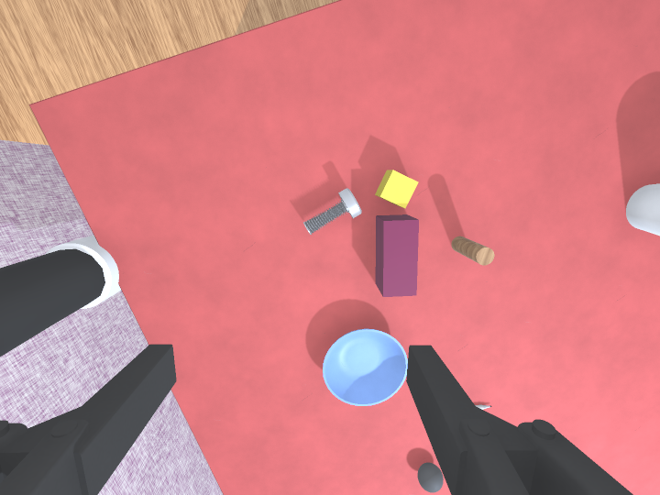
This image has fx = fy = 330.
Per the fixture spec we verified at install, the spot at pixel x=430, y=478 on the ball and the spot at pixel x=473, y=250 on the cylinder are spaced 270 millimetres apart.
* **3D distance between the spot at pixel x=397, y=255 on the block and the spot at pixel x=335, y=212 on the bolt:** 69 millimetres
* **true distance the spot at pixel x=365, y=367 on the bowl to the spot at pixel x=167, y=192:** 270 millimetres
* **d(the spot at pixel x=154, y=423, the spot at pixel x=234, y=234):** 330 millimetres
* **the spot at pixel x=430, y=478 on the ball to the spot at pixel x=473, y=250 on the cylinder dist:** 270 millimetres
